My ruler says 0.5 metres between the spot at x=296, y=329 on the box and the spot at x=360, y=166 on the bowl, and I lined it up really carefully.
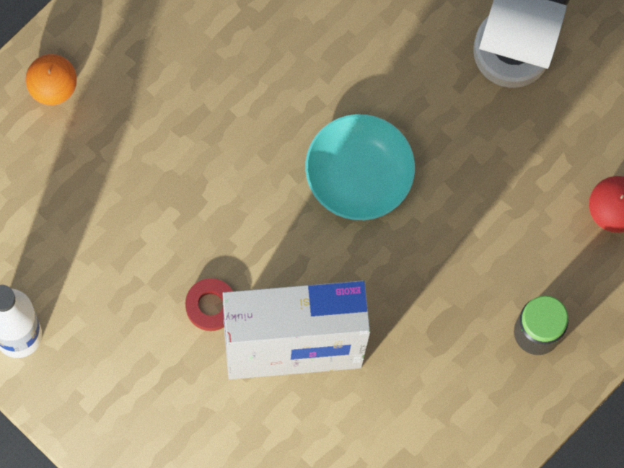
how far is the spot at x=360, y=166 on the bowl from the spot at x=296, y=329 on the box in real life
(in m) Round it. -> 0.5 metres.
